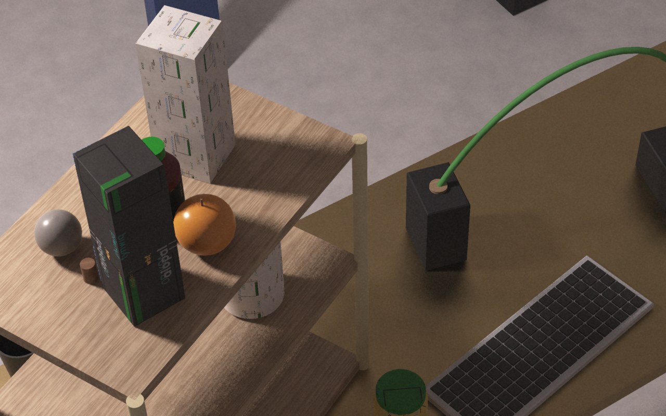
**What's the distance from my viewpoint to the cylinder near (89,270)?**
1.6 meters.

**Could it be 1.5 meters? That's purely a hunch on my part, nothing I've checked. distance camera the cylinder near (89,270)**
1.6 meters.

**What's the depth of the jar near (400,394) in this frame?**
2 meters.

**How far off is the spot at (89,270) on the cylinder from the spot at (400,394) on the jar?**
0.5 meters.

